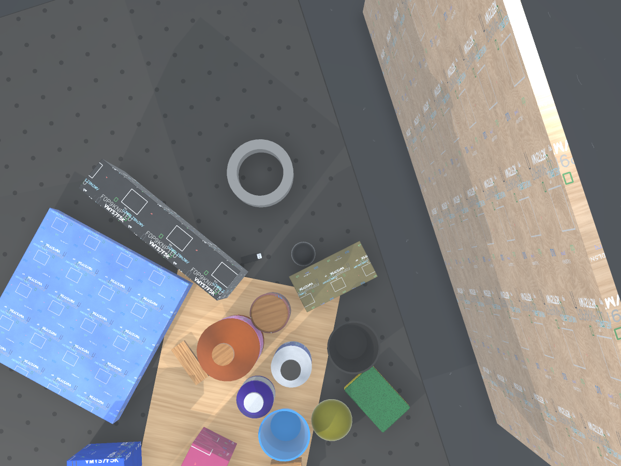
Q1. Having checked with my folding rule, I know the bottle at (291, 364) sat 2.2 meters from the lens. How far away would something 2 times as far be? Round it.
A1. 4.4 meters

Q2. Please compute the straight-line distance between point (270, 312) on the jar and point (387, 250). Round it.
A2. 1.4 meters

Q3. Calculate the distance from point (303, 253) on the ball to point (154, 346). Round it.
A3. 0.4 meters

